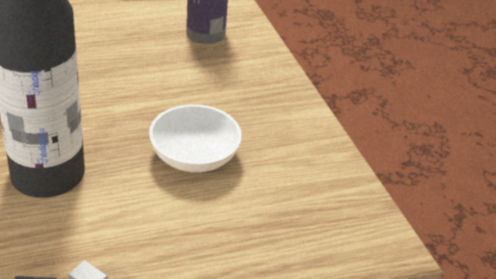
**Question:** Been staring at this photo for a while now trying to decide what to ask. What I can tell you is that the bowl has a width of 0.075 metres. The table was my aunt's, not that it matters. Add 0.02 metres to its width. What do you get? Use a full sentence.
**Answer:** That comes to 0.095 metres.

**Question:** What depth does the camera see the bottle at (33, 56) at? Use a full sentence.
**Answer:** The bottle at (33, 56) has a depth from the camera of 0.468 metres.

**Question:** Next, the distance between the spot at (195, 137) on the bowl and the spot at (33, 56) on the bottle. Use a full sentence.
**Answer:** The Euclidean distance from the spot at (195, 137) on the bowl to the spot at (33, 56) on the bottle measures 0.187 metres.

